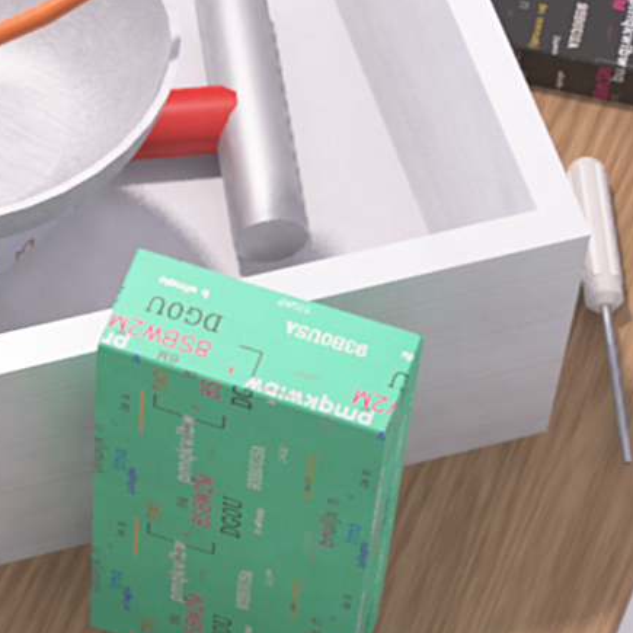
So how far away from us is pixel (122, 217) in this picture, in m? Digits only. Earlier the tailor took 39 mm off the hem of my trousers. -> 1.28
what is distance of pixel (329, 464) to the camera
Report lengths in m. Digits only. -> 1.059
